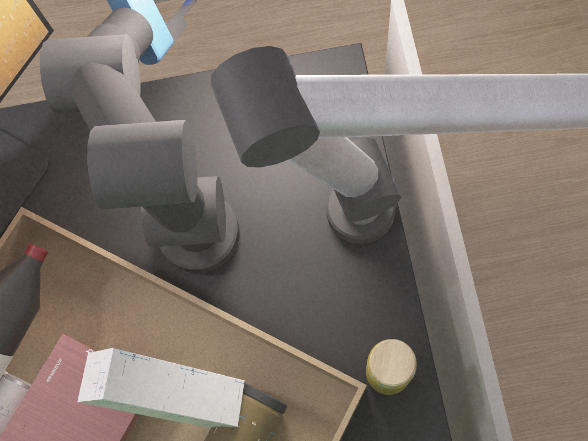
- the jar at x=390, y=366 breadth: 3 in
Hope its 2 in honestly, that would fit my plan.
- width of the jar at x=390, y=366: 3 in
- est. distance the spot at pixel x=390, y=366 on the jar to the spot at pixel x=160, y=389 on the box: 12 in
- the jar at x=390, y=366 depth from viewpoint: 45 in
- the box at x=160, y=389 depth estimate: 43 in
